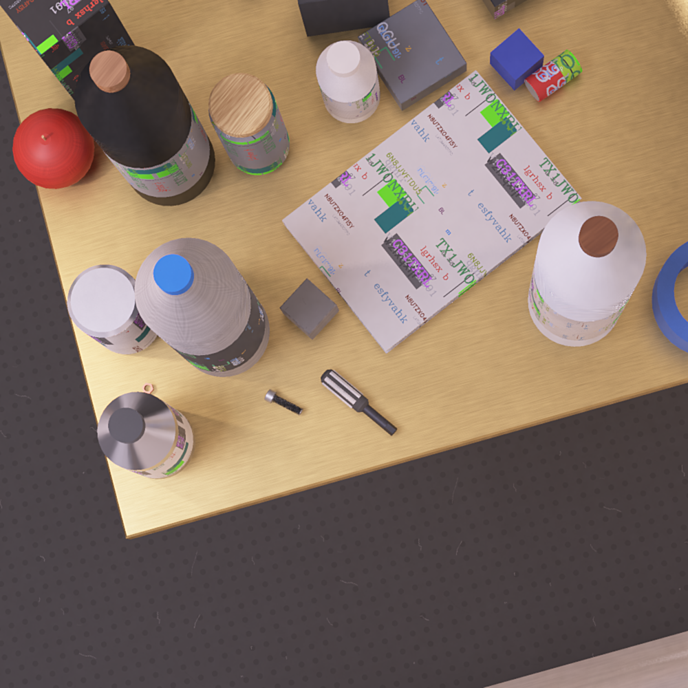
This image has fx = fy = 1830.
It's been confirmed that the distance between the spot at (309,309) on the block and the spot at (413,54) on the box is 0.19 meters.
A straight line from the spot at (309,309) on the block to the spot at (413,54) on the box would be 0.19 meters long.
